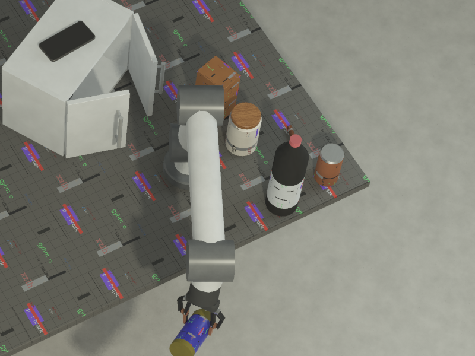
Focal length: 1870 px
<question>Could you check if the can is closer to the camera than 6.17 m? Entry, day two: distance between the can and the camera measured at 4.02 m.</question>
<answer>Yes</answer>
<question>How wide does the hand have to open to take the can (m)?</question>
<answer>Width-wise, the can comes in at 0.05 m.</answer>
